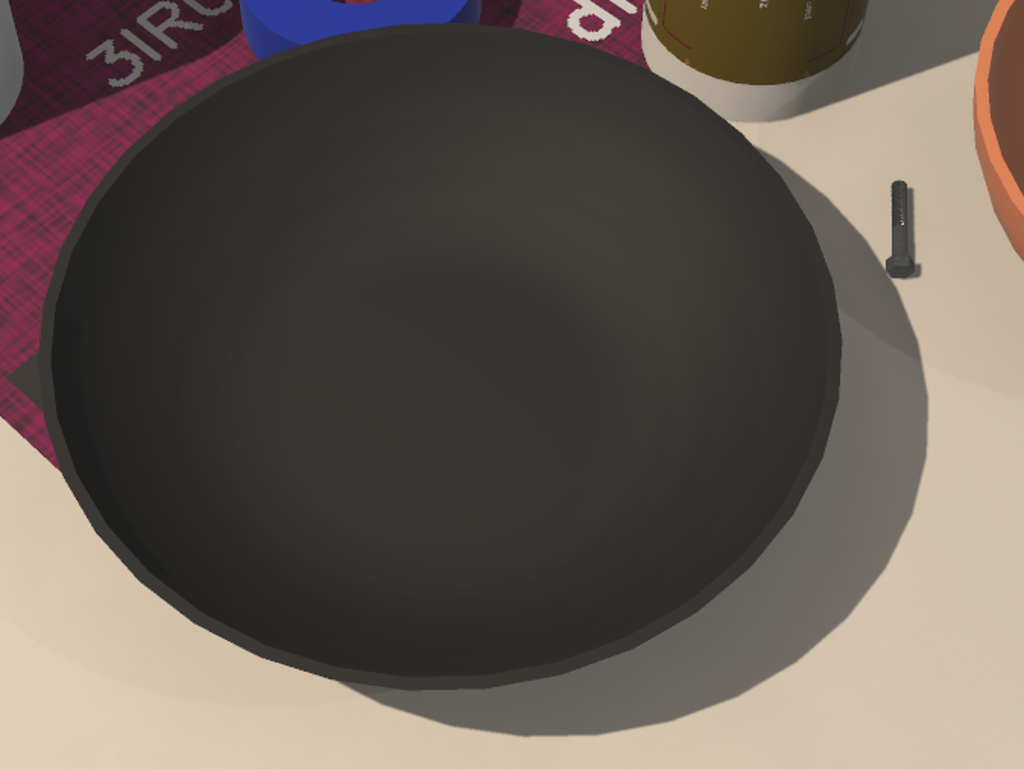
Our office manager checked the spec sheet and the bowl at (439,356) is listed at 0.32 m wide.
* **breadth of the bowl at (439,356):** 0.32 m
